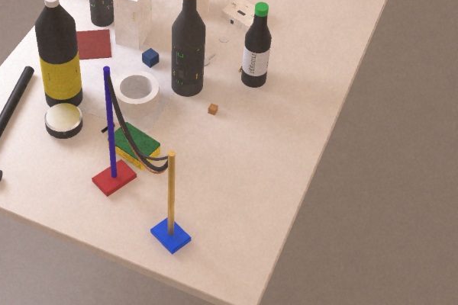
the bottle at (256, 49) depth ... 1.86 meters
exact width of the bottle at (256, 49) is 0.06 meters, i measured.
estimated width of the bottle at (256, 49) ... 0.06 meters
